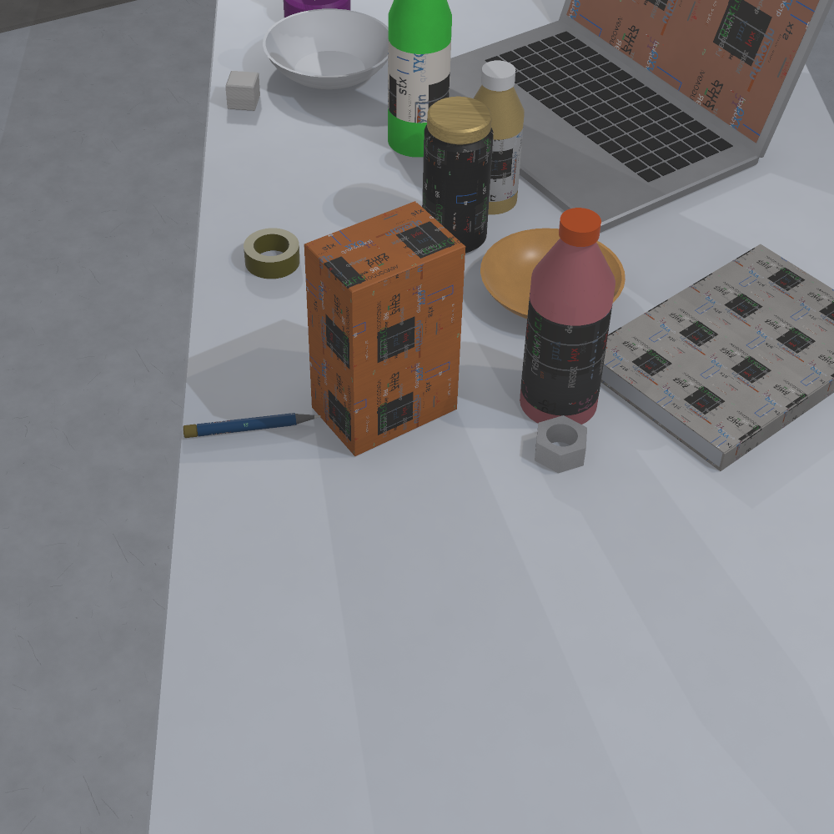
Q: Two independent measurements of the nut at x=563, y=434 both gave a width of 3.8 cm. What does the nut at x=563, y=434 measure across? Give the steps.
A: Real size = 3.8 cm (from the question)
Answer: 3.8 cm
